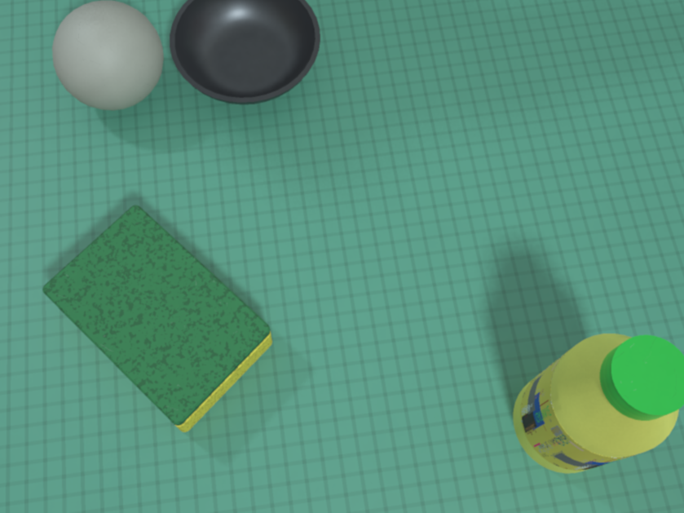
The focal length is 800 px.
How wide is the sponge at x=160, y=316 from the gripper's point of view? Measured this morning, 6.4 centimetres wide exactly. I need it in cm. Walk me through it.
Actual size = 6.4 cm (from the question)
Answer: 6.4 cm
